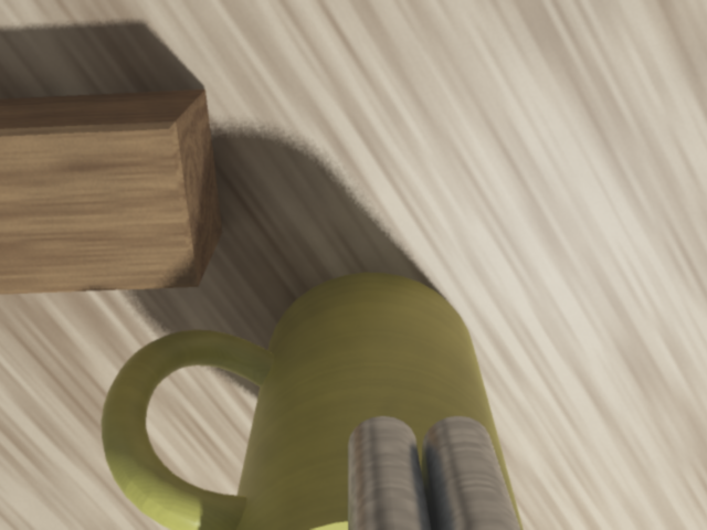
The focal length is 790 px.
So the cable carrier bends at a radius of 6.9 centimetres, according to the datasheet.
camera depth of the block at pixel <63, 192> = 18.9 centimetres.
